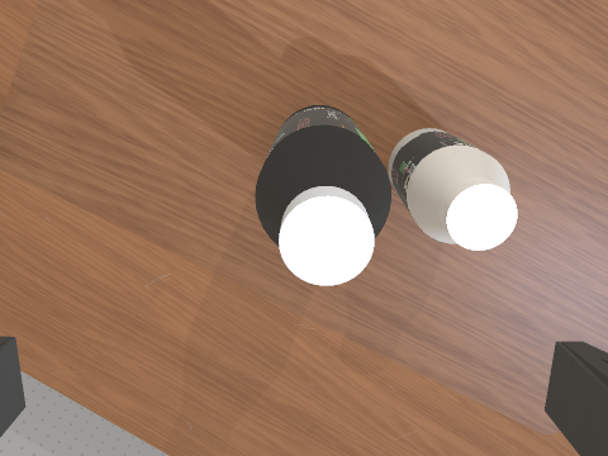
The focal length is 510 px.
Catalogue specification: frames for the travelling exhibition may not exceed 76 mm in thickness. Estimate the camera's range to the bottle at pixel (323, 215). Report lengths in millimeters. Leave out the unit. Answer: 156
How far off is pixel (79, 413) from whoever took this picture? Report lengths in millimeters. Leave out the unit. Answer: 643
